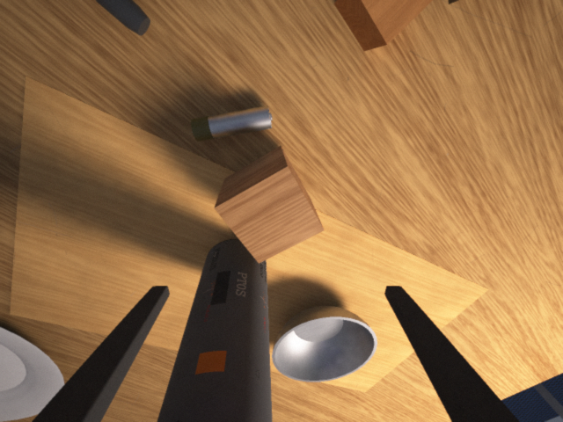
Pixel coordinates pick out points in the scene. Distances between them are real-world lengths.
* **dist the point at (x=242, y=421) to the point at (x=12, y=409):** 37.8 centimetres
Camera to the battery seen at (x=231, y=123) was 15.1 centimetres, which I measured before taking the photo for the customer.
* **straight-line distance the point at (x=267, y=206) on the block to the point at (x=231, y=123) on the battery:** 5.8 centimetres
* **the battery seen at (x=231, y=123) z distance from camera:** 15.1 centimetres
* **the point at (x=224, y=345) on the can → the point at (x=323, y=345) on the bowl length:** 19.5 centimetres
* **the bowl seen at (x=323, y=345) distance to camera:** 27.8 centimetres
